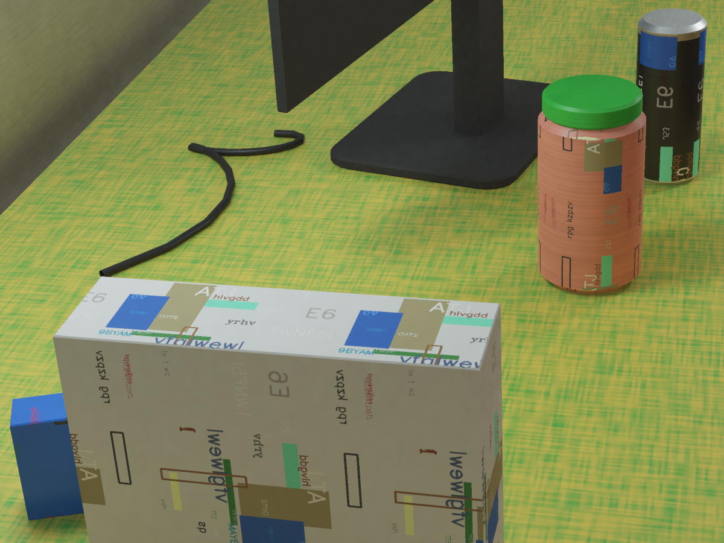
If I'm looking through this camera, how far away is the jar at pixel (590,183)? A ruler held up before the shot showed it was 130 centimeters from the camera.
130 centimeters
